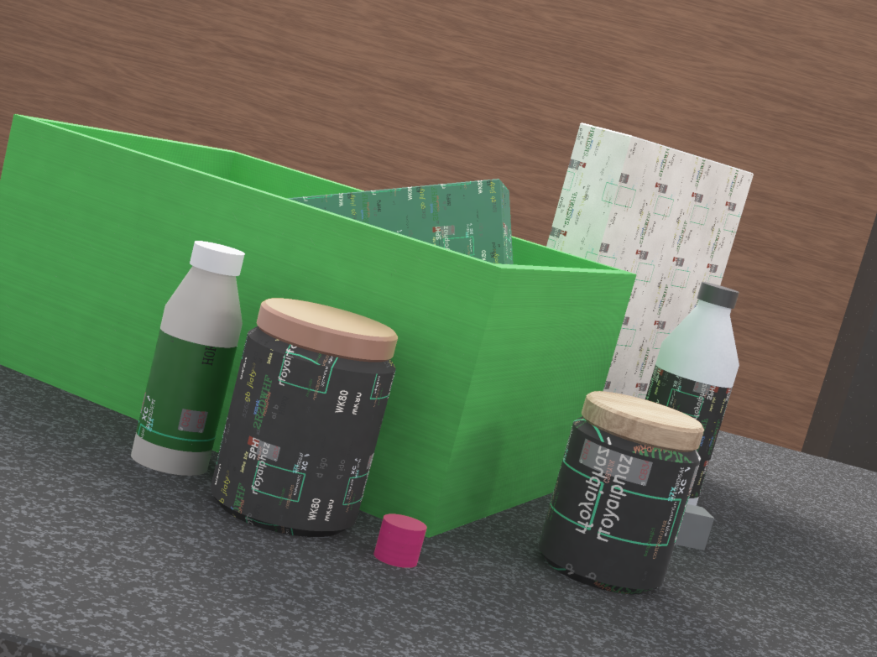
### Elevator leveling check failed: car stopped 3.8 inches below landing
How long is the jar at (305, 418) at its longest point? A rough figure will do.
roughly 5 inches

